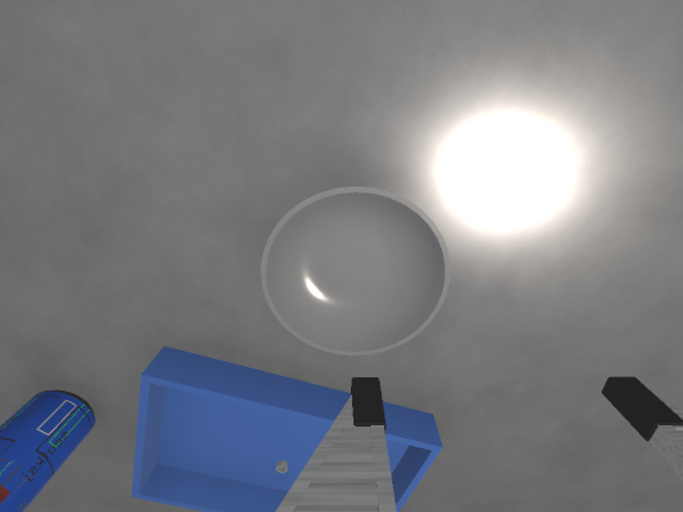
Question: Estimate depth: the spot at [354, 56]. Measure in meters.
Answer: 0.162 meters

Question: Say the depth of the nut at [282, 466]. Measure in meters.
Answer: 0.283 meters

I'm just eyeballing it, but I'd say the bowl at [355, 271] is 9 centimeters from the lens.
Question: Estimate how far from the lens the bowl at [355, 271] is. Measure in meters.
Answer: 0.208 meters

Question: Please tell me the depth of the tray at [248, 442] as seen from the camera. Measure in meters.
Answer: 0.278 meters

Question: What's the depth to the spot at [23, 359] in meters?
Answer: 0.249 meters

